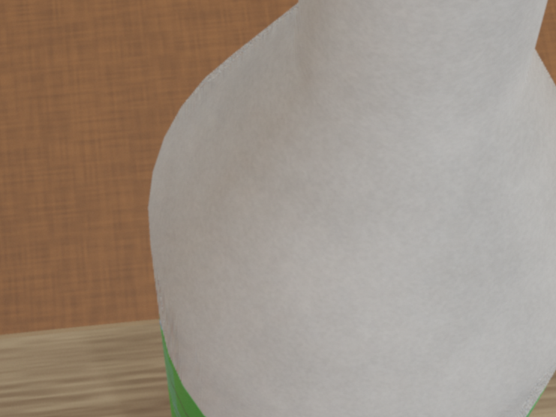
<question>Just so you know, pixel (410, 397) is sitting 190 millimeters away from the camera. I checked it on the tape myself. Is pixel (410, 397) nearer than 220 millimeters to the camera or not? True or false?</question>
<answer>true</answer>
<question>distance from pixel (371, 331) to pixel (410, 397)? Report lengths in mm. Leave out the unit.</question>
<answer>13</answer>
